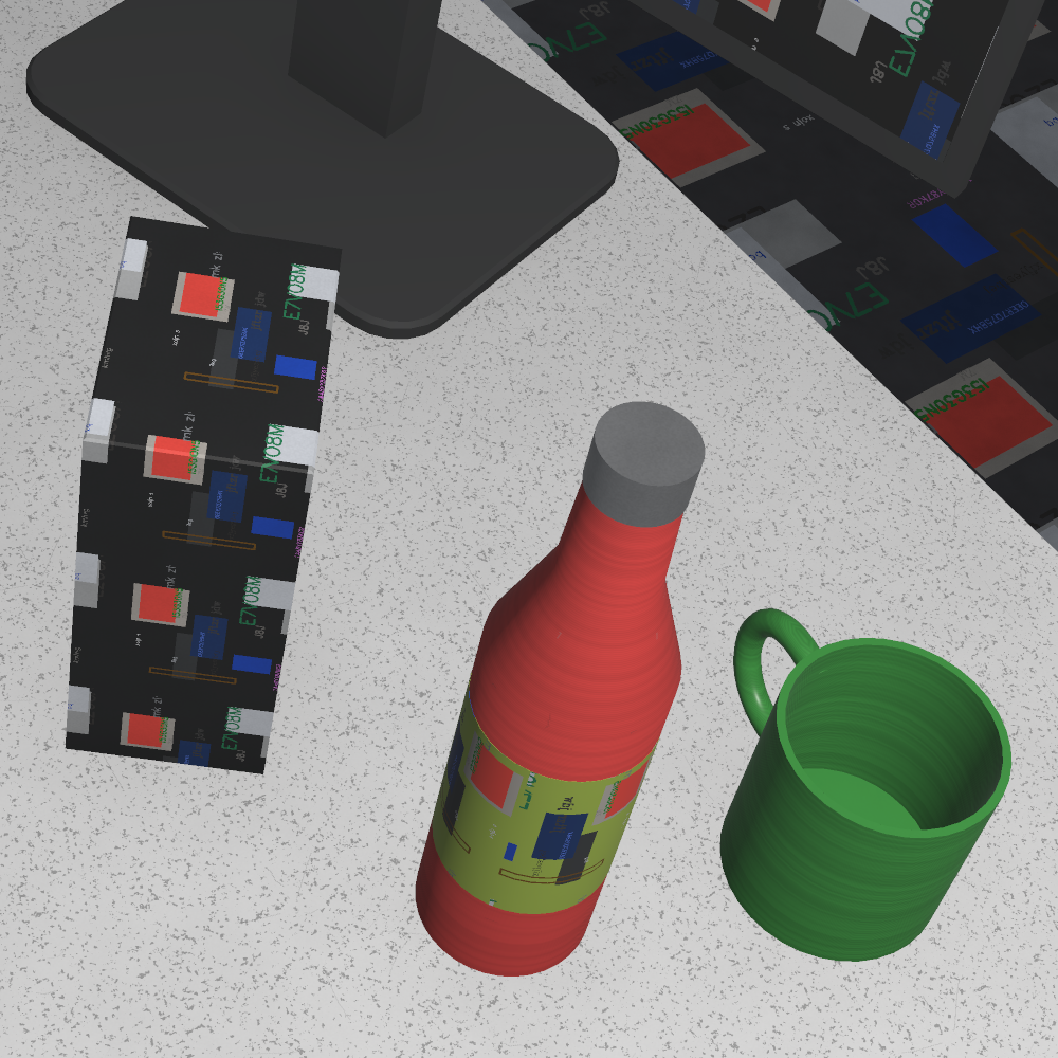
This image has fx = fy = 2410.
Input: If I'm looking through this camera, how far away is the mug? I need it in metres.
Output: 0.857 metres
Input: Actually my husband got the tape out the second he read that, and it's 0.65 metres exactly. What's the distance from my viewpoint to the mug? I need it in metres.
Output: 0.65 metres
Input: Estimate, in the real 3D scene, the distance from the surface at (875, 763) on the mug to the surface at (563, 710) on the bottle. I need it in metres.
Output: 0.158 metres
